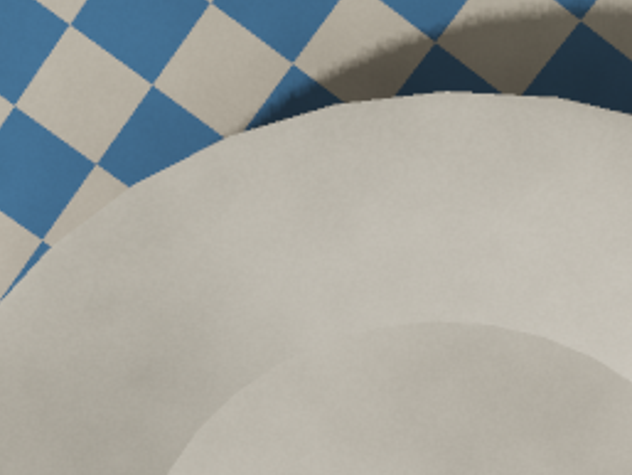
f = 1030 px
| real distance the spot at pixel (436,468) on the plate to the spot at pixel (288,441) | 3 cm |
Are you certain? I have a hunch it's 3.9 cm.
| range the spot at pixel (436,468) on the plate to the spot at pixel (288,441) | 3 cm |
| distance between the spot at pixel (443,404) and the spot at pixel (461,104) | 6.4 cm |
